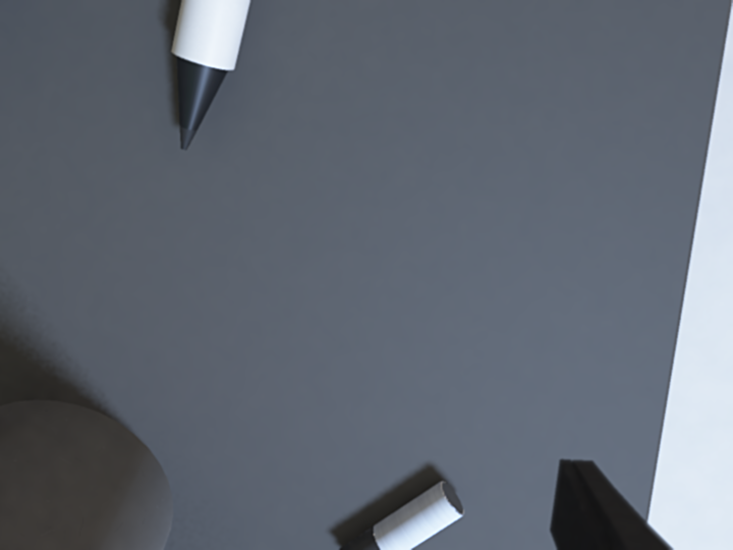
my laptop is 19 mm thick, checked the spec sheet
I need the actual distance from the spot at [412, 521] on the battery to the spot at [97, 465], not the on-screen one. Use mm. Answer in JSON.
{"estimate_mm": 113}

